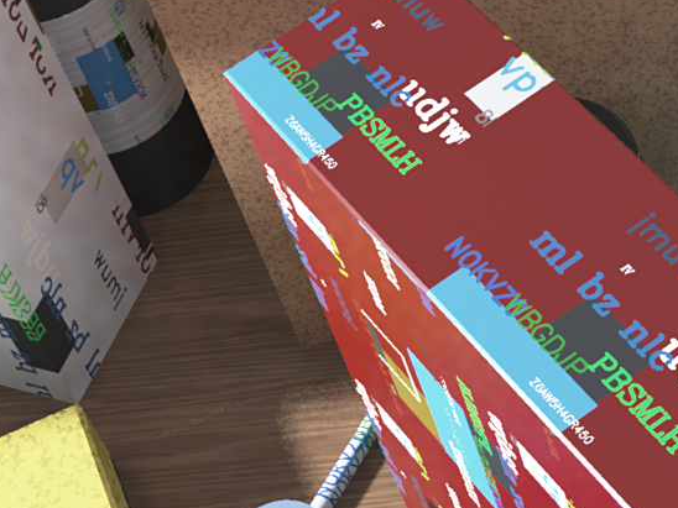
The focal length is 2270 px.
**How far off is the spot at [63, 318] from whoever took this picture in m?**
Approx. 0.831 m.

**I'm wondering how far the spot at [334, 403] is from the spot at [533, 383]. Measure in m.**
Approx. 0.361 m.

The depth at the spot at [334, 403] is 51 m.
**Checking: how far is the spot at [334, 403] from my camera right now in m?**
Roughly 0.825 m. The 51 m figure must have the wrong number or unit.

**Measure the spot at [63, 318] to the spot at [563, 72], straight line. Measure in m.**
Approx. 0.213 m.

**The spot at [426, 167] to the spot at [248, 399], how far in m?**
Approx. 0.338 m.

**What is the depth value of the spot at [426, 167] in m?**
Approx. 0.51 m.

